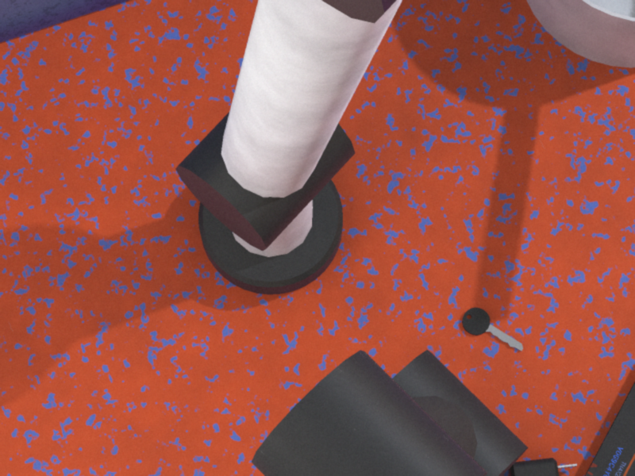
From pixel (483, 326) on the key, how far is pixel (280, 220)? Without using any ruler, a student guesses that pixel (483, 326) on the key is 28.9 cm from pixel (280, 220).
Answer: approx. 26.6 cm
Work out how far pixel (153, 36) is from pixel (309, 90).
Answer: approx. 61.9 cm
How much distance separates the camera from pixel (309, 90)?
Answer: approx. 105 cm
